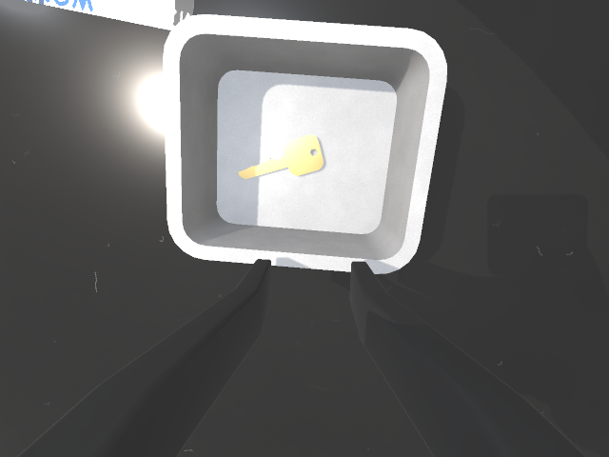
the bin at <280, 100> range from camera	17.4 centimeters
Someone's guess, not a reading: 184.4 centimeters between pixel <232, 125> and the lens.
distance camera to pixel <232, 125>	17.8 centimeters
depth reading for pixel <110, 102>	18 centimeters
